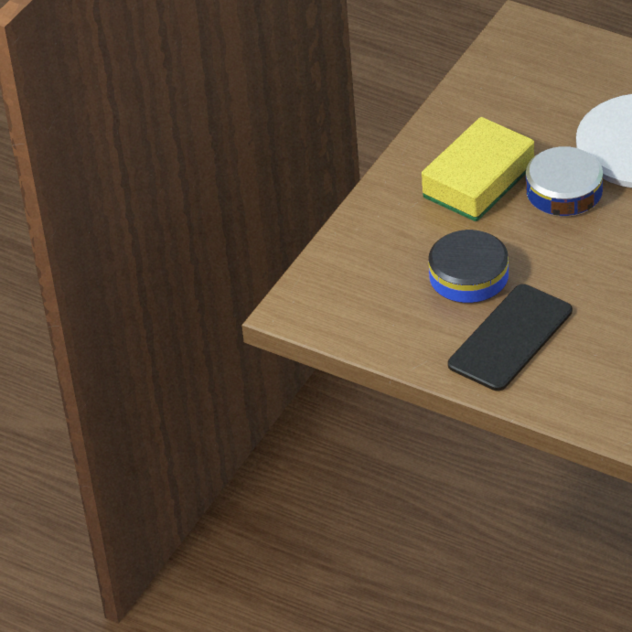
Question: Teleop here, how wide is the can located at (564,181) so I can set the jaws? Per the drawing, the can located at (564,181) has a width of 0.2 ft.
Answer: 0.2 ft

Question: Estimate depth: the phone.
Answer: 6.7 ft

